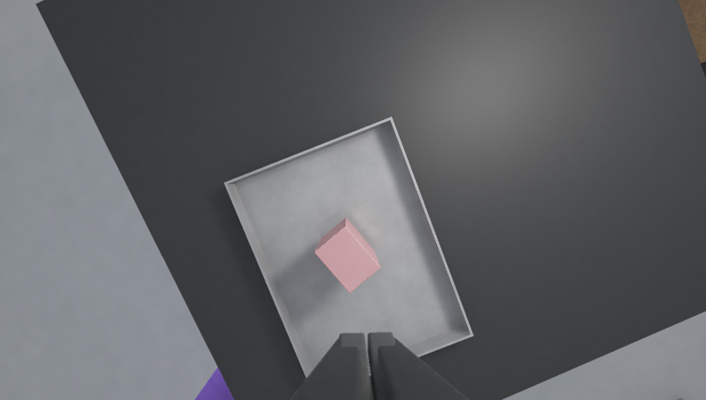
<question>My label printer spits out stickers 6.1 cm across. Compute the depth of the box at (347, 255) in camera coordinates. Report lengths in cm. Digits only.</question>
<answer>32.2</answer>
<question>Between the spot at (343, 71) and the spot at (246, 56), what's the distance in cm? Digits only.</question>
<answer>13.3</answer>
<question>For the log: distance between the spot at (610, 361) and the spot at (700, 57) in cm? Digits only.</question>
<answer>119.3</answer>
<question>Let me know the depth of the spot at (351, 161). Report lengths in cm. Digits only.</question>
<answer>39.4</answer>
